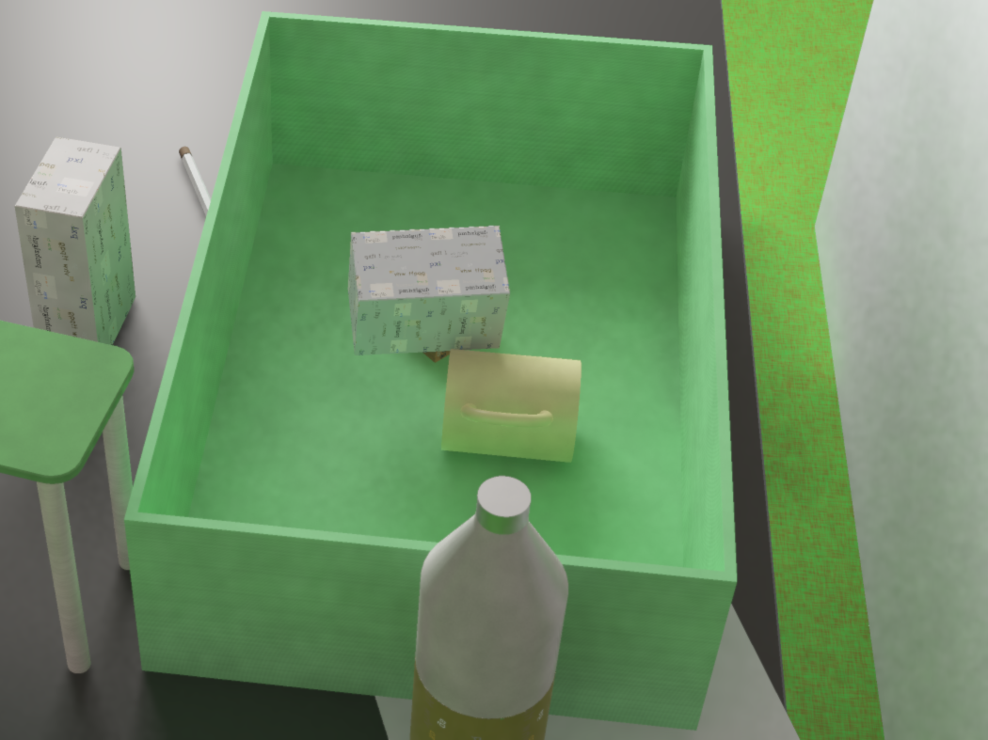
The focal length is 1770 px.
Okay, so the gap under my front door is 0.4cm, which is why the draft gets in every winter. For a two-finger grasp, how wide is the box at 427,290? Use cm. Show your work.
Distance ~ 136.9 cm
Endpoints: (348, 294), (508, 286)
Span in the image = sqrt((508 - 348)**2 + (294 - 286)**2) = 160 px
True span = distance * span in the image / focal length = 136.9 * 160 / 1770 = 12.4 cm
